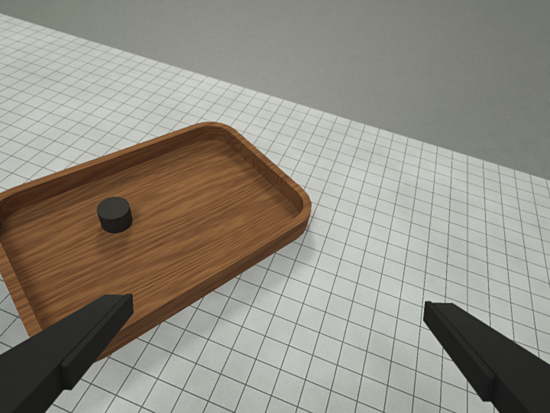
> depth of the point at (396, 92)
196.6 centimeters
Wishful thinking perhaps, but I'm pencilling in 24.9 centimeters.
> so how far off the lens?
196.6 centimeters
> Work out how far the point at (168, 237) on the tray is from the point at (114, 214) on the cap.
3.6 centimeters
